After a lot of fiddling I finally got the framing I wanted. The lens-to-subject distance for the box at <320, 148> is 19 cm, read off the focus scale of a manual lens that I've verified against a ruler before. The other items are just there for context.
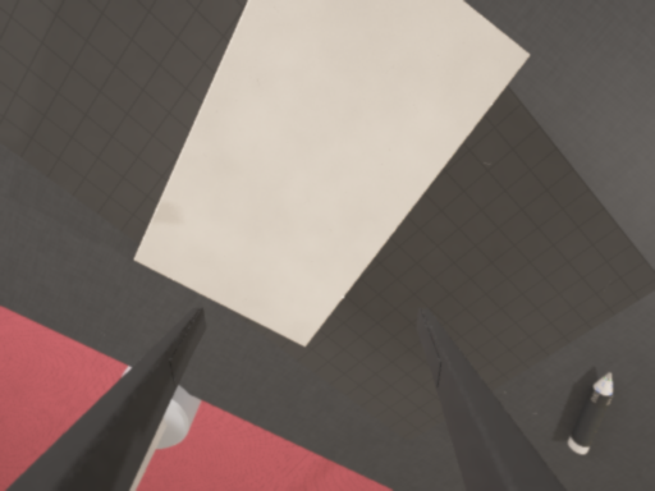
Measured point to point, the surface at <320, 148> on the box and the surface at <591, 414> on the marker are 37.1 cm apart.
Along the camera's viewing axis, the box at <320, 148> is 19 cm out.
